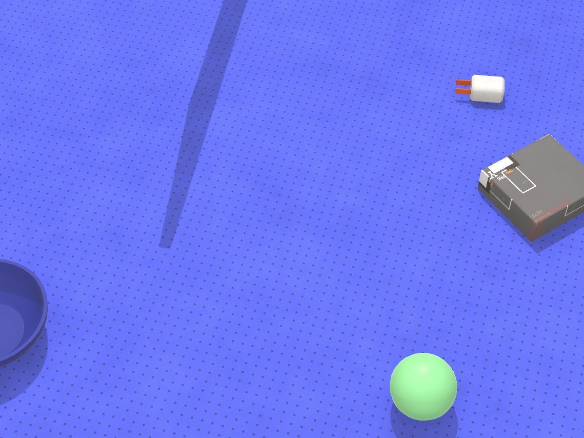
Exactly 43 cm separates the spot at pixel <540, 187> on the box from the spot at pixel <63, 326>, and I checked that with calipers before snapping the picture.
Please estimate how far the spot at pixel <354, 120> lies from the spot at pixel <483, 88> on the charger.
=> I get 12.7 cm.
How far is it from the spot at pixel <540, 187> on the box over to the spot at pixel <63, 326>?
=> Straight line: 43 cm.
